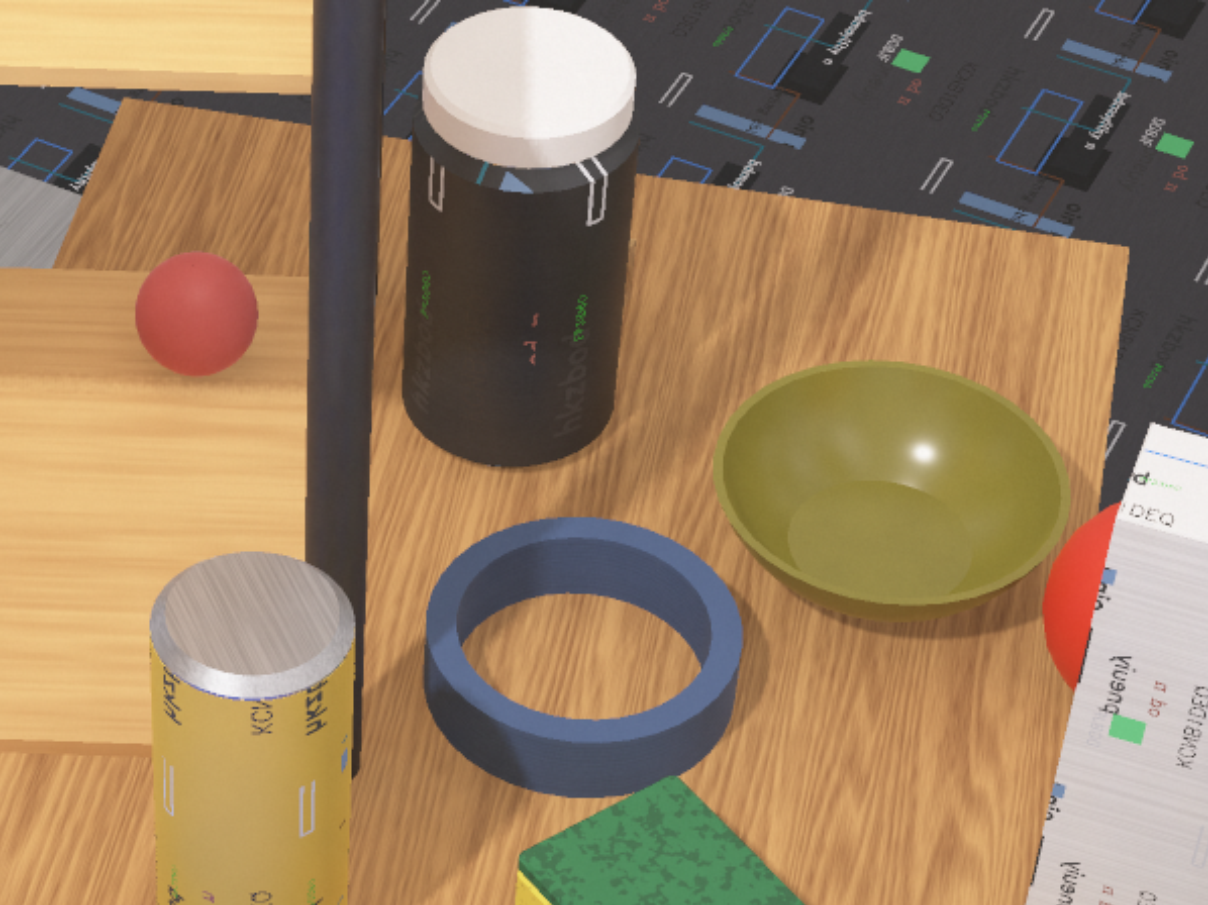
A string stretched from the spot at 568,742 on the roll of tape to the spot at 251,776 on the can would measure 146mm.
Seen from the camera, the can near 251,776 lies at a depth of 971mm.
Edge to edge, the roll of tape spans 92mm.
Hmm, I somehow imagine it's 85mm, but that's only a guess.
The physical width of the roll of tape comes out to 92mm.
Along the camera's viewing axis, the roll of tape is 1085mm out.
